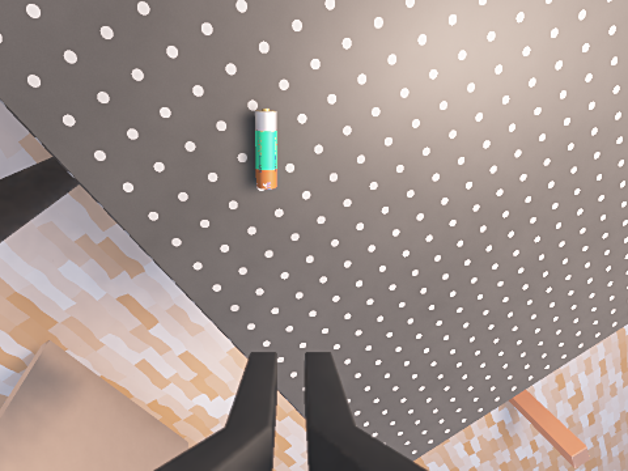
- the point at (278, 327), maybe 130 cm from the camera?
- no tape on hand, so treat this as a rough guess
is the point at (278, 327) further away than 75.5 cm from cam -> no
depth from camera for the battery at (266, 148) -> about 21.7 cm
